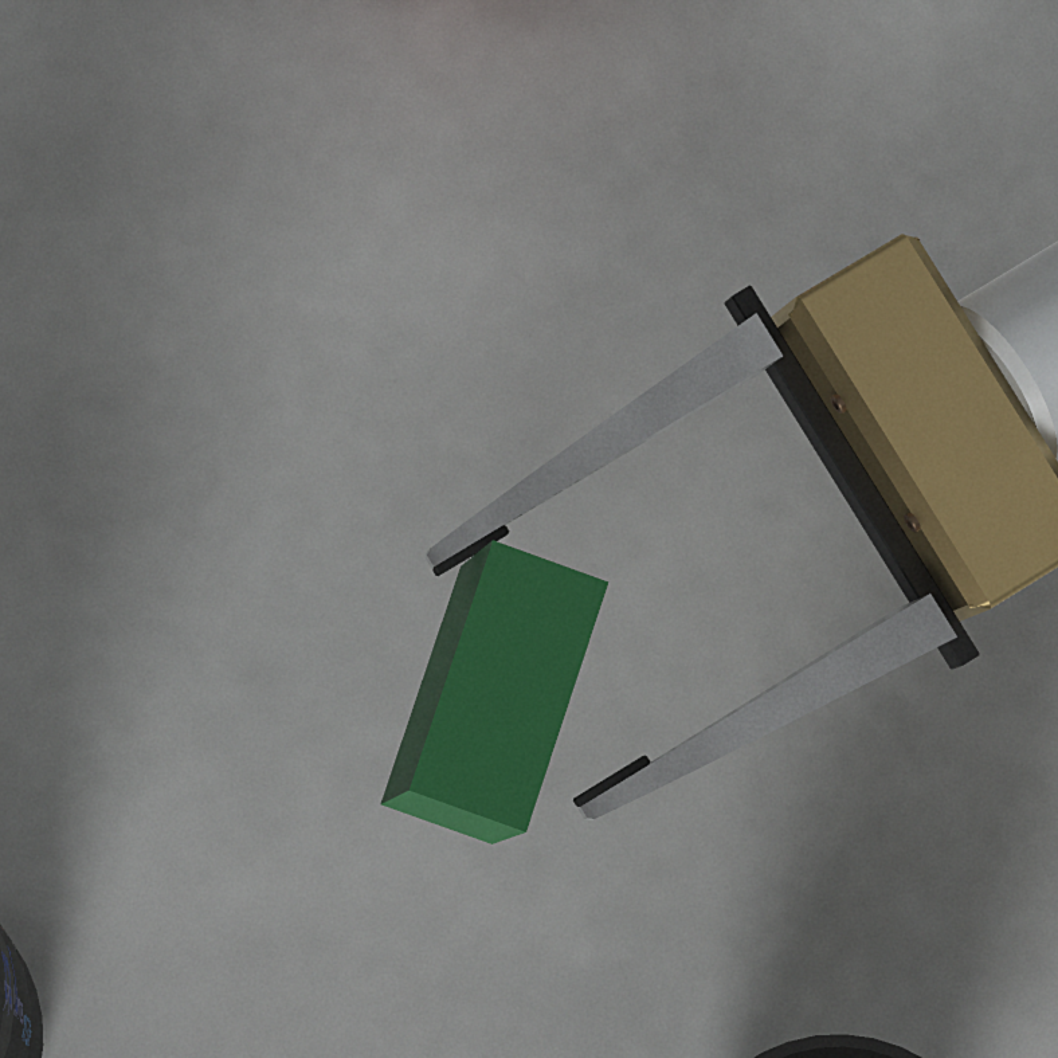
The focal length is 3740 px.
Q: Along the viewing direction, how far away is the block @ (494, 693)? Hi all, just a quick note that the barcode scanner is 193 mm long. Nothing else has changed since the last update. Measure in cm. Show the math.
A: True size ≈ 6.9 cm
Opposite edges: (449, 828), (541, 557)
Size in pixels = sqrt((541 - 449)^2 + (828 - 557)^2) = 286 px
Depth = focal length * true size / size in pixels = 3740 * 6.9 / 286 = 90.2 cm
